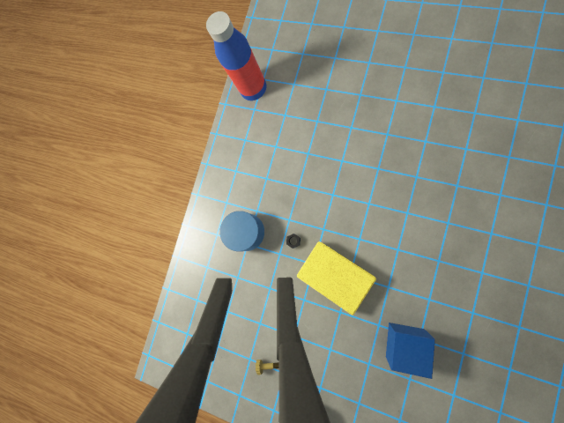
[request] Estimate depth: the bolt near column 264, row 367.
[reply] It's about 40.1 cm away.
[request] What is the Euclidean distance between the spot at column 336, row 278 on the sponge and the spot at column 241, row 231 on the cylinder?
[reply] ~14.7 cm
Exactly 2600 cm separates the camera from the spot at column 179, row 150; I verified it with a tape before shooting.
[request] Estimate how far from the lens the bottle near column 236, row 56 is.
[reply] Estimated at 37 cm.
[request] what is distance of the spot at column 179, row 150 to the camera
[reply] That 2600 cm doesn't fit this picture. I'd estimate 125.3 cm.
